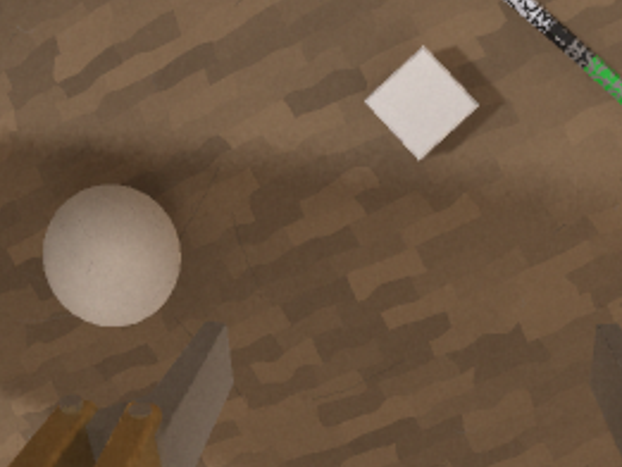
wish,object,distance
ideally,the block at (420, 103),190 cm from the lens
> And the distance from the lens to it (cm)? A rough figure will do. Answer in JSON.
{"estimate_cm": 23}
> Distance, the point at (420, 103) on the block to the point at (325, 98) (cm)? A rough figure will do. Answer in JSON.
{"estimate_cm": 5}
